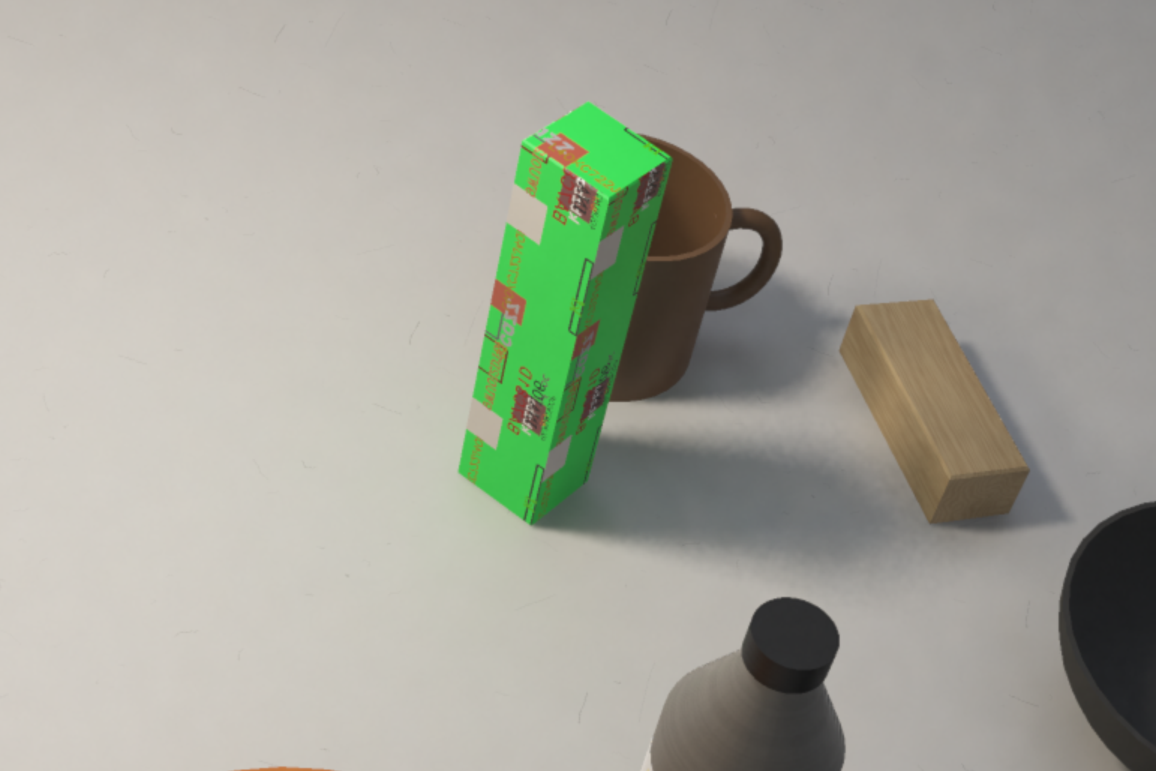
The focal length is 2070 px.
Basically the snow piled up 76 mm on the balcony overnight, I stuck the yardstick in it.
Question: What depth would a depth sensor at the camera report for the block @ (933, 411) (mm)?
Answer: 985mm, roughly.

